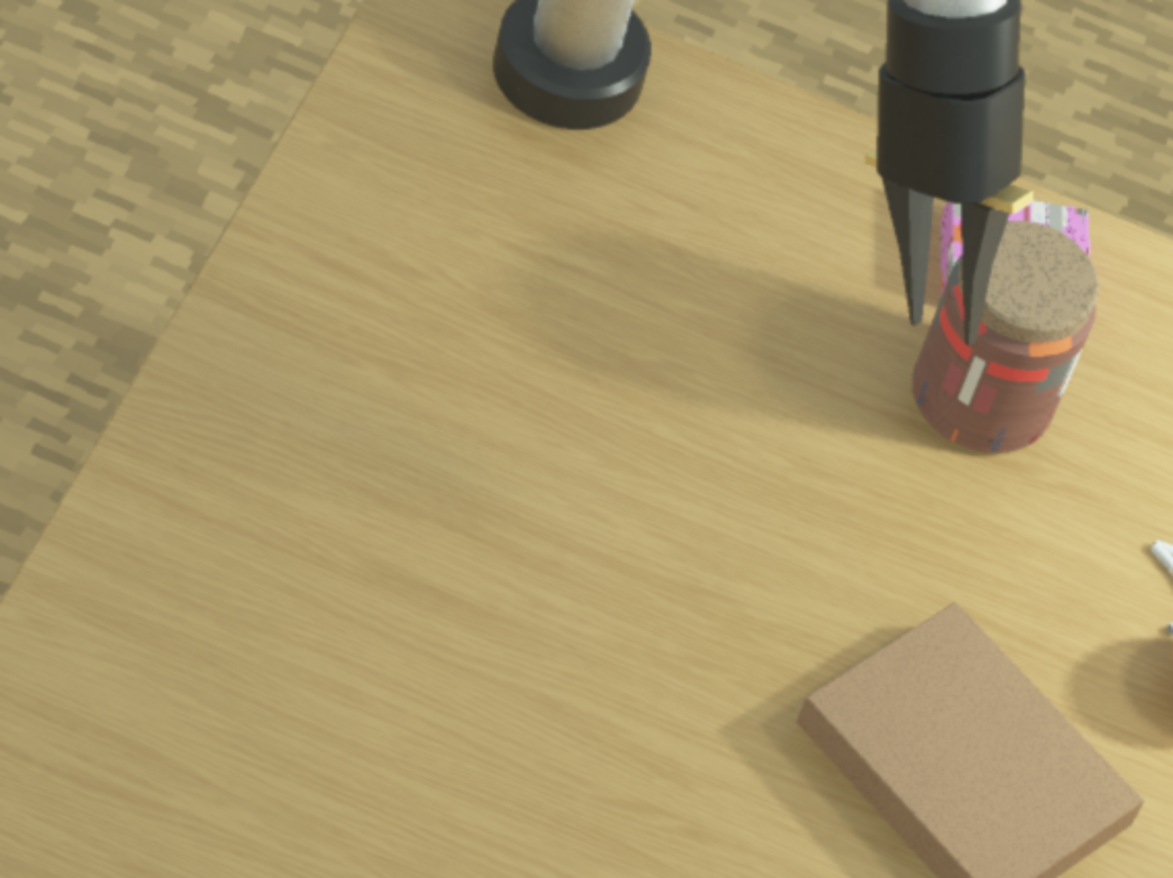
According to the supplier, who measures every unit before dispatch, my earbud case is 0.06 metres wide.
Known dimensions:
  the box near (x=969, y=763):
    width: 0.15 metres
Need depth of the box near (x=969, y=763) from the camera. 2.15 metres.
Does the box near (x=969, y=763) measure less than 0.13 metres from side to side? No.
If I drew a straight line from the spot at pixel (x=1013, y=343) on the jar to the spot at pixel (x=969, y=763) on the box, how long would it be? 0.23 metres.
